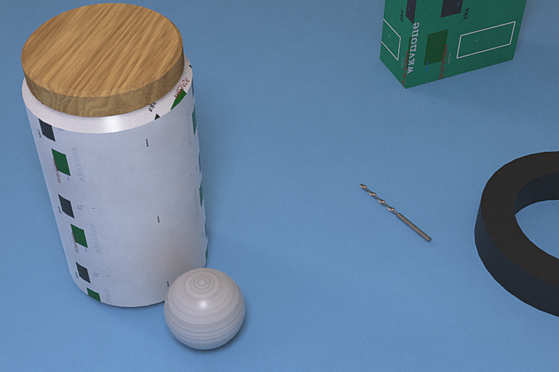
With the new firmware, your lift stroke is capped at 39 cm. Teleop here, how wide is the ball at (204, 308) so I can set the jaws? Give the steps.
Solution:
Depth ≈ 44.1 cm
Edge pixels: (164, 308), (244, 308)
Apparent span = 244 − 164 = 80 px
Focal length ≈ 850 px
Physical span = depth × apparent span / focal length = 44.1 × 80 / 850 = 4.2 cm
